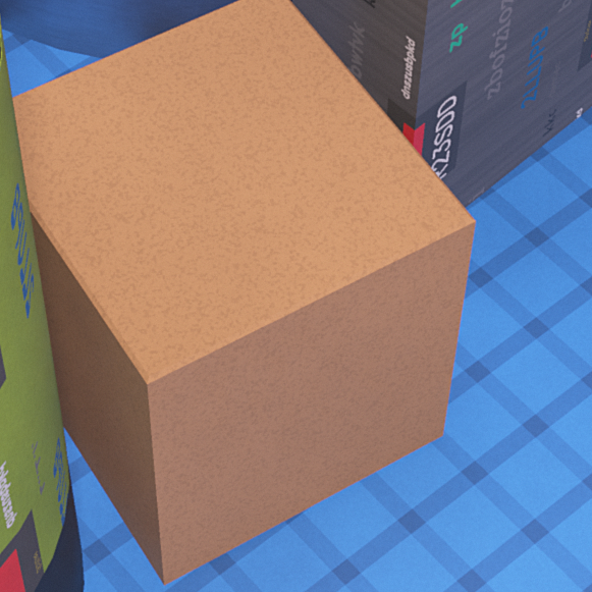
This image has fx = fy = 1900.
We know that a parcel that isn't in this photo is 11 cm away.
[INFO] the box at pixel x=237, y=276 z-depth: 33.2 cm
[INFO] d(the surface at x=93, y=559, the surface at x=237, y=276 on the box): 8.3 cm
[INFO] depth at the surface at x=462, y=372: 41.2 cm
